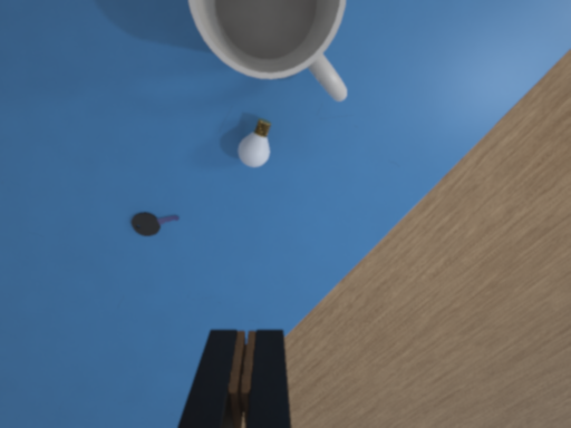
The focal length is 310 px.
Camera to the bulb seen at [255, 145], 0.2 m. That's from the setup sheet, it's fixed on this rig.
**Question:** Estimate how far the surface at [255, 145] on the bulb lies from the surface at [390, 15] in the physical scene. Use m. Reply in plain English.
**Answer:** It comes to 0.111 m.

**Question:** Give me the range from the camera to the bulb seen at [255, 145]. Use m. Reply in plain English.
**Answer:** Based on your figure, 0.2 m.

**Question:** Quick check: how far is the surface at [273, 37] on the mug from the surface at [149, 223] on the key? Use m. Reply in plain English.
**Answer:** 0.162 m

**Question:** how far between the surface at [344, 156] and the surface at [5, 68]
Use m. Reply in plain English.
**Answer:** 0.22 m

